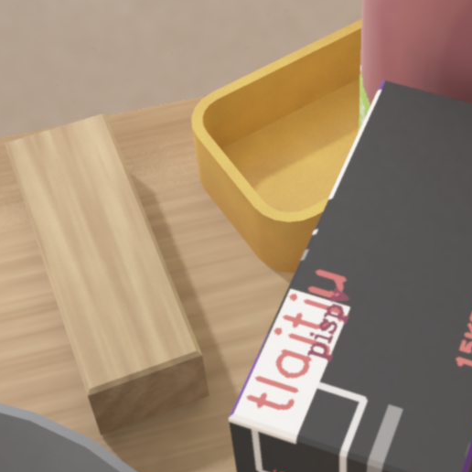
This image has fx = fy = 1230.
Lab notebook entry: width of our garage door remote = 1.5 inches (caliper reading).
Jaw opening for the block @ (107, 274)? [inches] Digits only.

1.5

